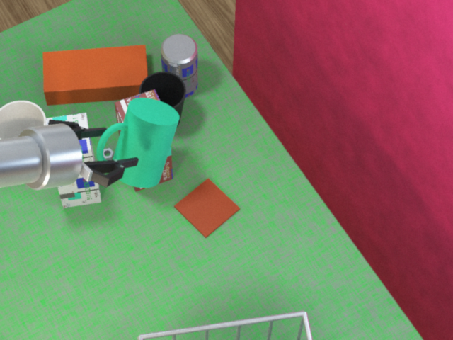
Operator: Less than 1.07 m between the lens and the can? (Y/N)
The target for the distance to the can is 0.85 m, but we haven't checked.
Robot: N
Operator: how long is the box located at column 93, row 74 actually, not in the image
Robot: 0.19 m
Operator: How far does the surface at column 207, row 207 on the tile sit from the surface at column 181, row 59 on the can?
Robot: 0.27 m
